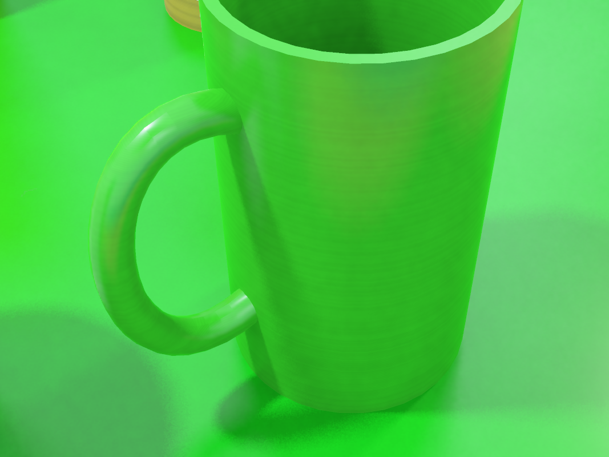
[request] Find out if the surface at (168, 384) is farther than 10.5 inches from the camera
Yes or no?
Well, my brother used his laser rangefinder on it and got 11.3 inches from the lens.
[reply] Yes
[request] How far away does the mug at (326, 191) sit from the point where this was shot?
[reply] 8.4 inches
